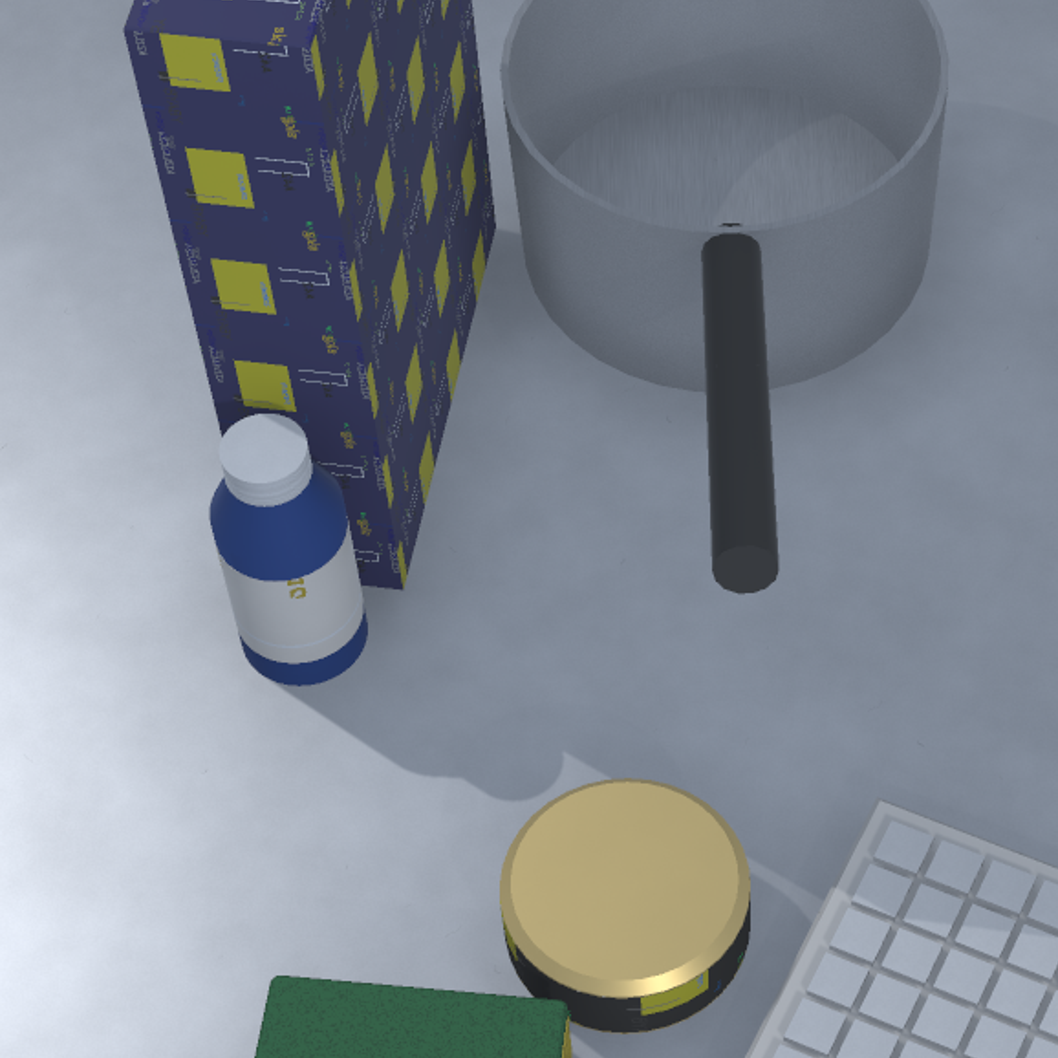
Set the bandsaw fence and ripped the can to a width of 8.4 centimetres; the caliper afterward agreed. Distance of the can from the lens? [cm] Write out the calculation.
Physical size ≈ 8.4 cm (as stated)
Edge pixels: (500, 906), (749, 906)
Apparent size = 749 - 500 = 249 px
Focal length ≈ 2960 px
Depth = focal length · physical size / apparent size = 2960 · 8.4 / 249 = 99.9 cm
